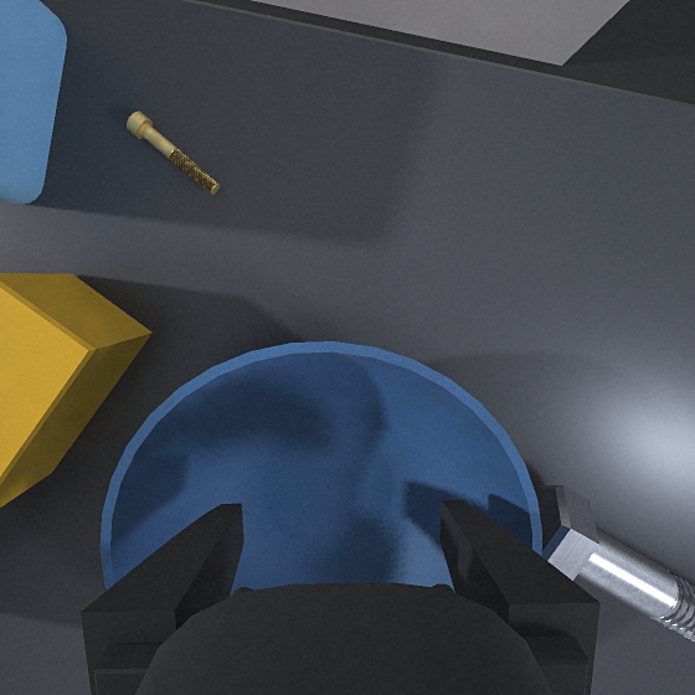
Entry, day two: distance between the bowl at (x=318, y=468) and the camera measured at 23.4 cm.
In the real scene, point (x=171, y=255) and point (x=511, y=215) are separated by 17.4 cm, point to point.
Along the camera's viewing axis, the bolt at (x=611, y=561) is 21.4 cm out.
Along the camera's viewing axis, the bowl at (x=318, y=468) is 23.4 cm out.
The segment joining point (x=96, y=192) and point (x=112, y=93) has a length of 4.7 cm.
